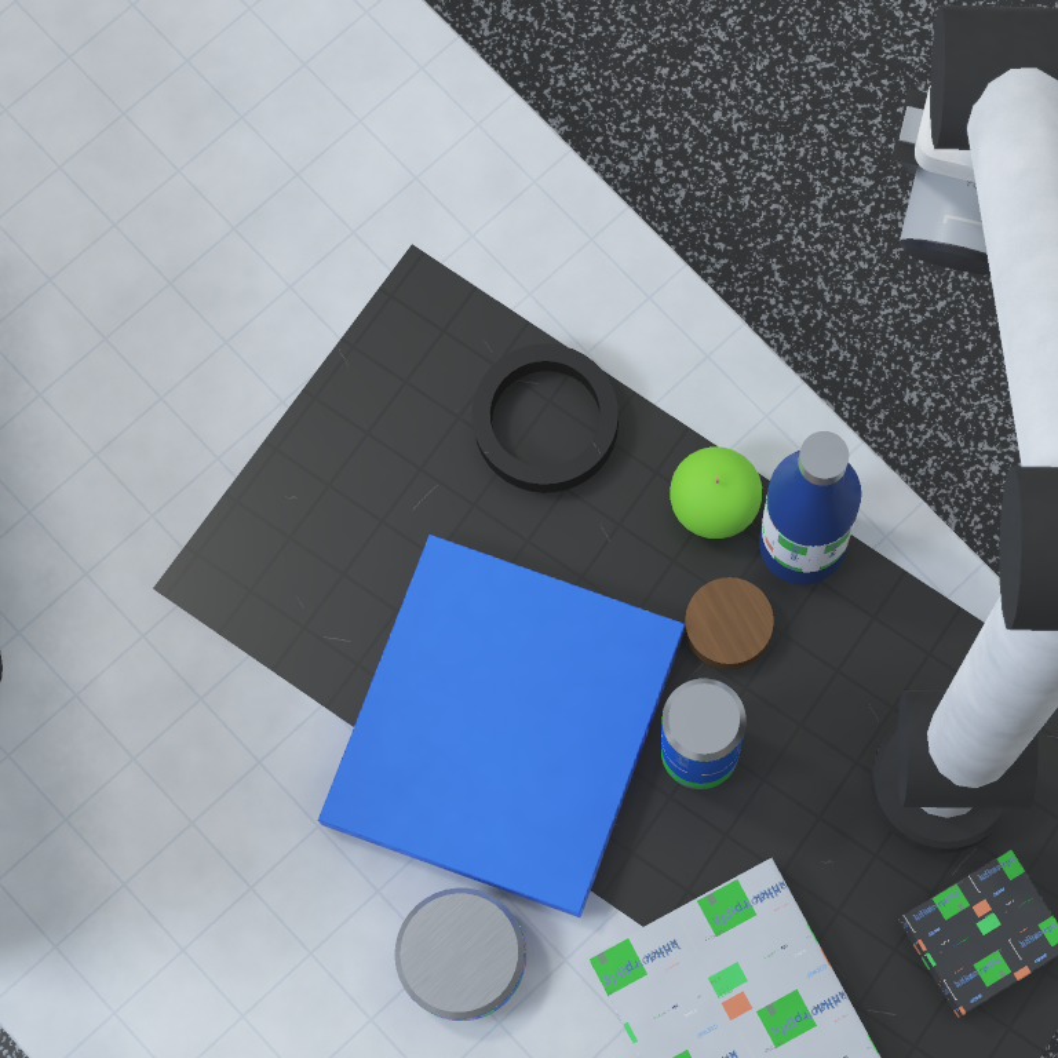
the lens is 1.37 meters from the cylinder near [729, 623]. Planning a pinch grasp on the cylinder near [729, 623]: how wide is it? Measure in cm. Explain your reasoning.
Distance = 137.0 cm (given)
Edges: (685, 623), (772, 623)
Span in pixels = 772 − 685 = 87 px
Focal length ≈ 2620 px
True span = distance × span in pixels / focal length = 137.0 × 87 / 2620 = 4.5 cm
